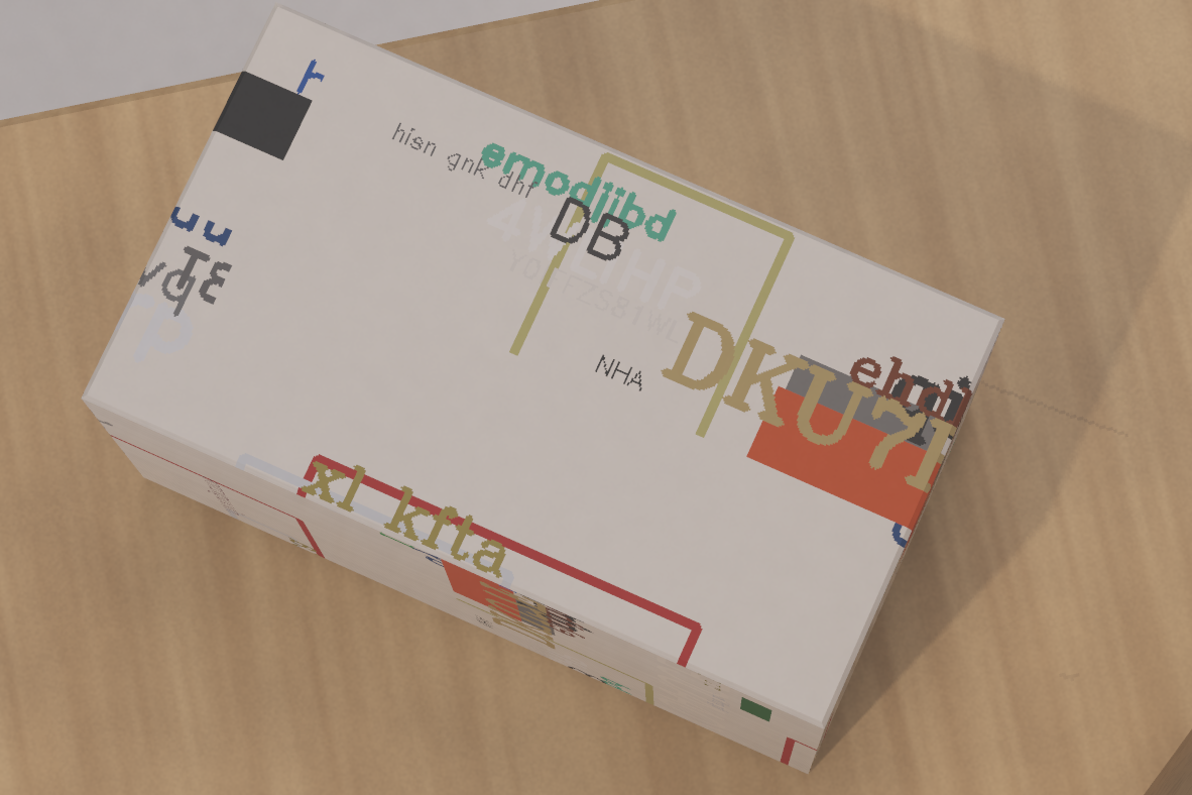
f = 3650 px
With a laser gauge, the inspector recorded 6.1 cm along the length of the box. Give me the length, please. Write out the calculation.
True size ~ 6.1 cm, as given
So the length is 6.1 cm.
